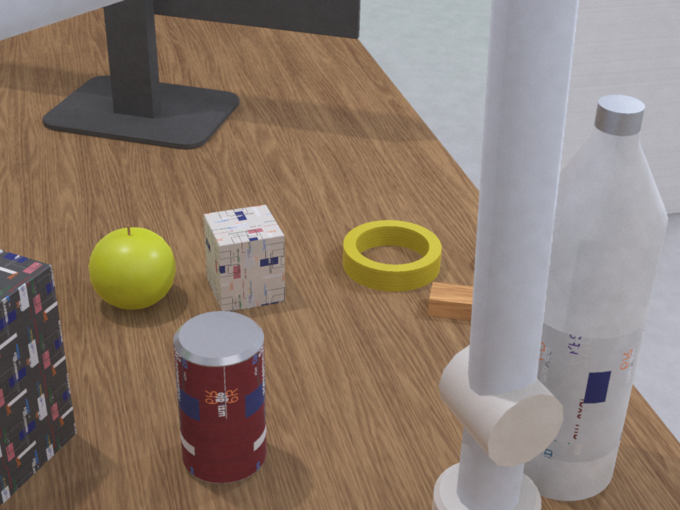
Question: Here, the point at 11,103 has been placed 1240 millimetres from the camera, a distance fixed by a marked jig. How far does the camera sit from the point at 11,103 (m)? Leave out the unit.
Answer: 1.24

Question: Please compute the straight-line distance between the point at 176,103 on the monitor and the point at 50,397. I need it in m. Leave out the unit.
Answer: 0.585

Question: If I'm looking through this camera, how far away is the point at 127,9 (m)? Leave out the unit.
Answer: 1.132

